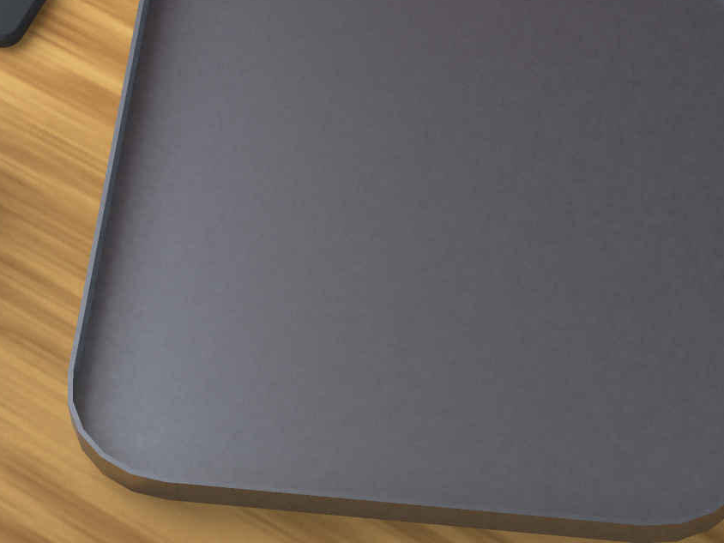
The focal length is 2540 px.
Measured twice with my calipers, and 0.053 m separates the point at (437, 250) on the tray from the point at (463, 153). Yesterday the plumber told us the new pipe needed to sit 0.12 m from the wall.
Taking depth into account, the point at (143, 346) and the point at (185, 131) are 0.113 m apart.
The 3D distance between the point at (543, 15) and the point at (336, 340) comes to 0.198 m.
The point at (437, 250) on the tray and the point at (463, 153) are 0.053 m apart.
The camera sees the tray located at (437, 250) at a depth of 1.09 m.
